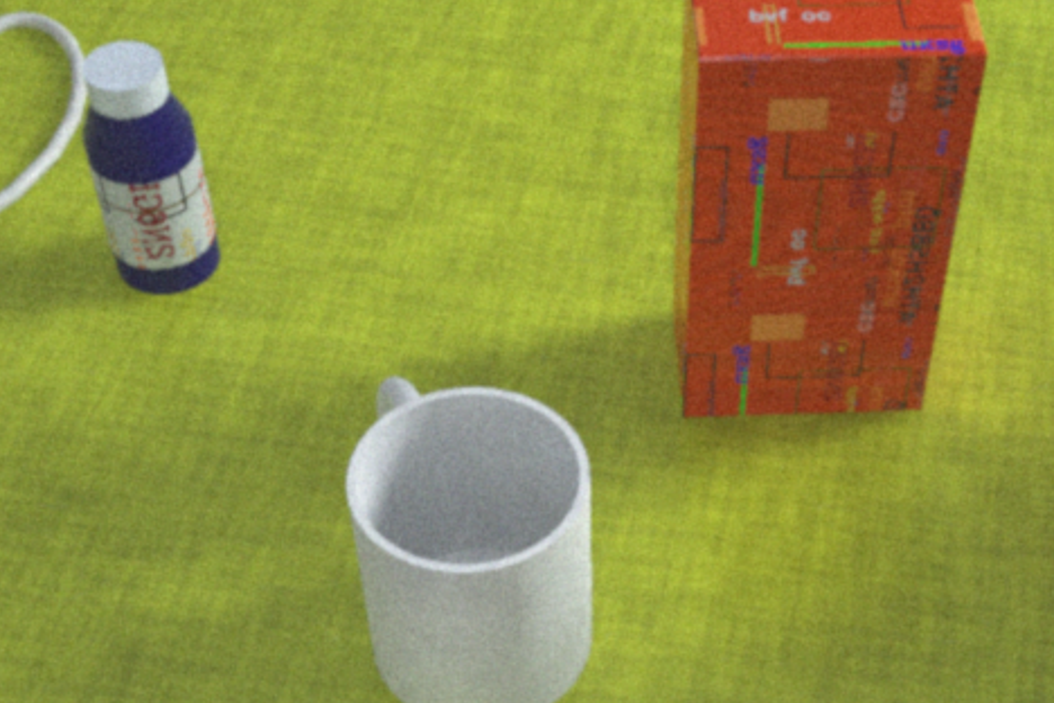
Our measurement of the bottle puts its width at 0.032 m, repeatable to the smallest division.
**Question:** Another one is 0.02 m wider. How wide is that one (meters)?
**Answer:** 0.052

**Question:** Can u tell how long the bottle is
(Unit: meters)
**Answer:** 0.079

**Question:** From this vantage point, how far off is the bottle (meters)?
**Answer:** 0.562

